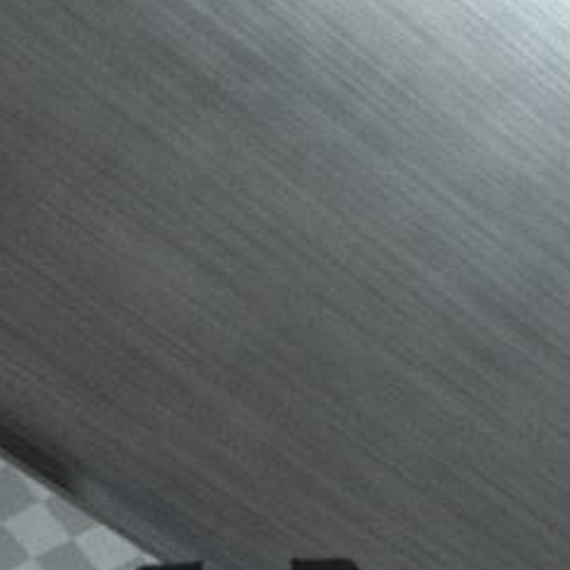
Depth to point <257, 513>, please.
10in

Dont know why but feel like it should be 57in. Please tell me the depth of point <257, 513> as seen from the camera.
10in

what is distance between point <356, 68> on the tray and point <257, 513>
4in

